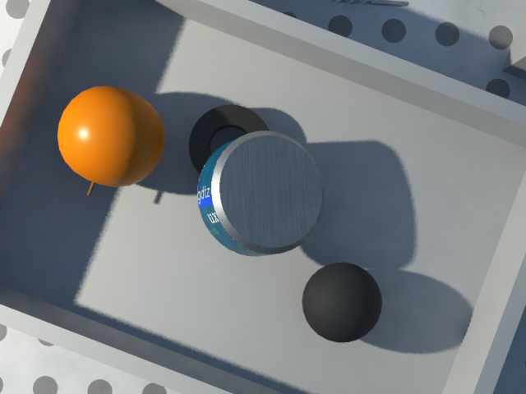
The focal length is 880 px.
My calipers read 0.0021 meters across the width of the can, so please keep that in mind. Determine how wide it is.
0.0021 meters can't be right. It looks like about 0.088 meters.
